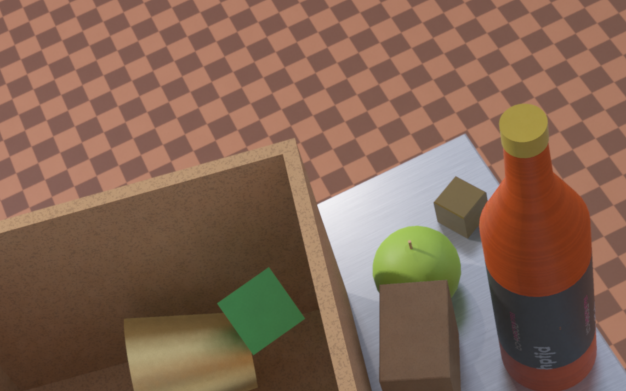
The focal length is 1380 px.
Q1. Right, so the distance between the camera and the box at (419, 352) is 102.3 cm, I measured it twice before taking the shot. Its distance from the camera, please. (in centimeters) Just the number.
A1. 102.3

